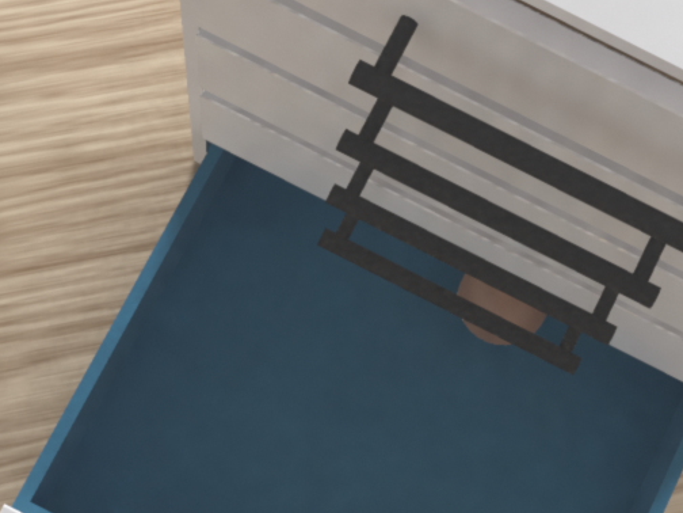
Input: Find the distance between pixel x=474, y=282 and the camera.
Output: approx. 1026 mm
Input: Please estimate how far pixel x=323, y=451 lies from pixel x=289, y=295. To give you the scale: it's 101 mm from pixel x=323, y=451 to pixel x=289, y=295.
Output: 101 mm
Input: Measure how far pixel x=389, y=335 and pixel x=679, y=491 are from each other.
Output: approx. 210 mm
